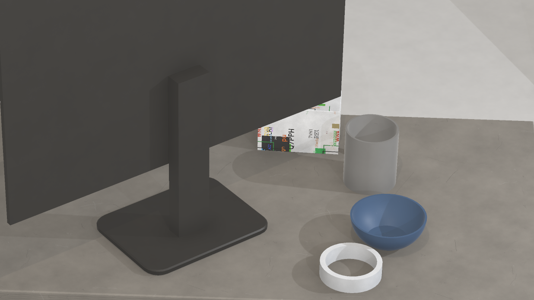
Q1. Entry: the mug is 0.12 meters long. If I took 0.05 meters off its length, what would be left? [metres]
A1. 0.07 meters.

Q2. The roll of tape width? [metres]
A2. Approx. 0.09 meters.

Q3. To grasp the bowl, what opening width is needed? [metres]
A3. Approx. 0.11 meters.

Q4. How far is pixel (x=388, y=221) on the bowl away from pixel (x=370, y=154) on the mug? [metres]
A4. Approx. 0.1 meters.

